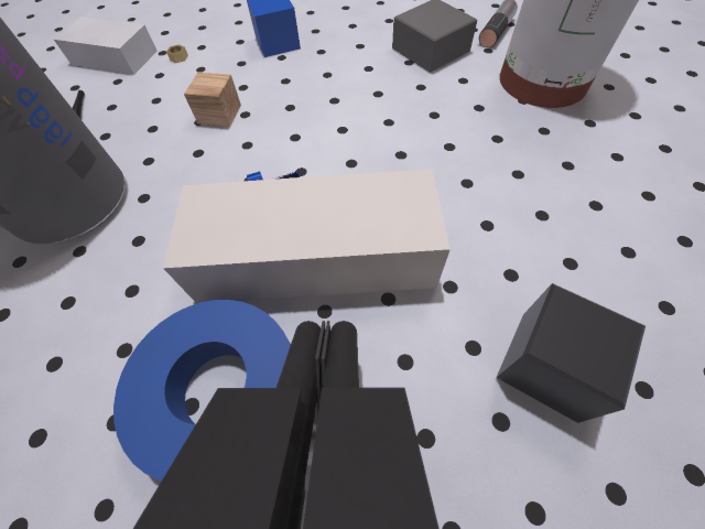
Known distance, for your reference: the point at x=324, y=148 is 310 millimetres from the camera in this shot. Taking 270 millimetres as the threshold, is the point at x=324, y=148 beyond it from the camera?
yes
